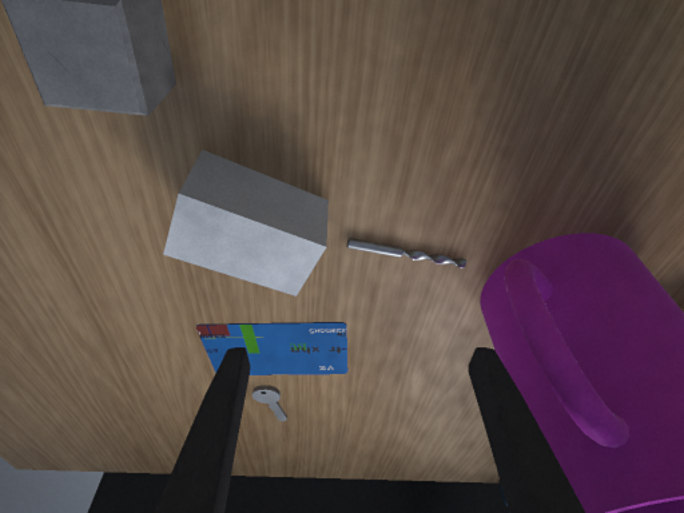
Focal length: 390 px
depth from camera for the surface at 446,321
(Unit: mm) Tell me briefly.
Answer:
It's roughly 222 millimeters from the lens.
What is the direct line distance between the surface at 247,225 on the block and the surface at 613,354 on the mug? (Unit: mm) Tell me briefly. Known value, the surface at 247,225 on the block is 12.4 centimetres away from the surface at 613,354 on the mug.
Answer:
124 millimeters, going by the figure you gave.
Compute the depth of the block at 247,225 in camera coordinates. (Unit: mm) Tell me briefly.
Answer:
That's 126 millimeters.
